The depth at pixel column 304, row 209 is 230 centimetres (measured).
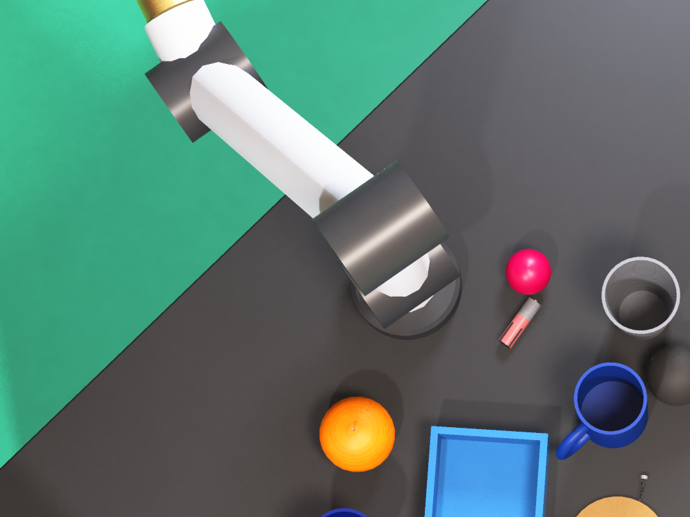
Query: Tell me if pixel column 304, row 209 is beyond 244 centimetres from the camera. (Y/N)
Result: N
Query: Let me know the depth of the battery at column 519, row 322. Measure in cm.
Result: around 254 centimetres
